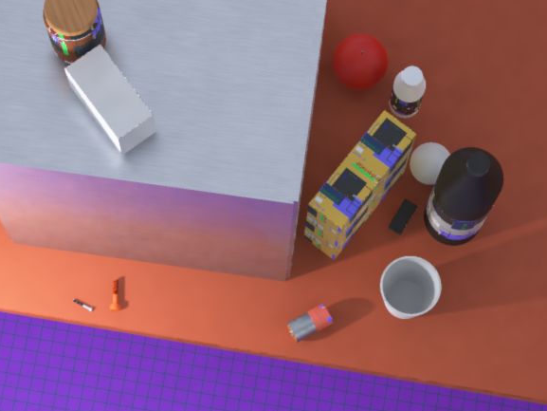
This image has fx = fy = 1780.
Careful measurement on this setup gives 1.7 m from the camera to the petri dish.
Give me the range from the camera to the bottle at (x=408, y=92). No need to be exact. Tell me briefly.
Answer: Approximately 2.6 m.
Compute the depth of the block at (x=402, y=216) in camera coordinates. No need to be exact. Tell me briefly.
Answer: It's about 2.7 m away.
